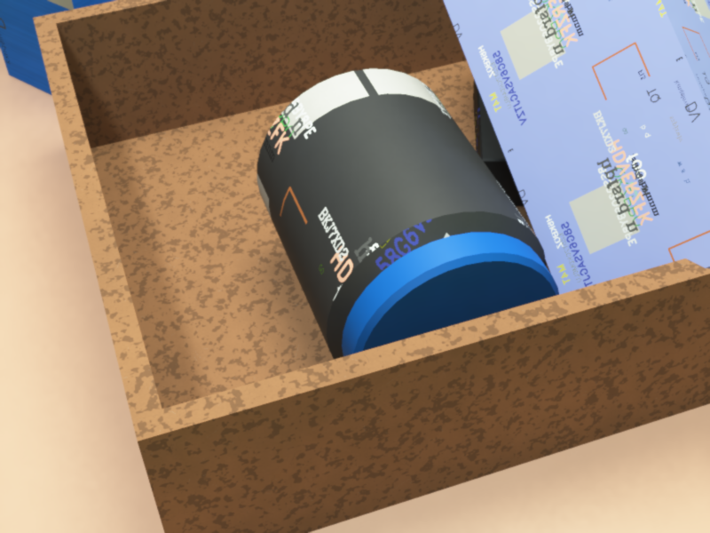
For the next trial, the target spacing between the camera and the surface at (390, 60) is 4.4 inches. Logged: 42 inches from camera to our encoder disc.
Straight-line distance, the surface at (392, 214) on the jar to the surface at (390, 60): 8.7 inches.
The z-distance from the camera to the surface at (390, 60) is 22.5 inches.
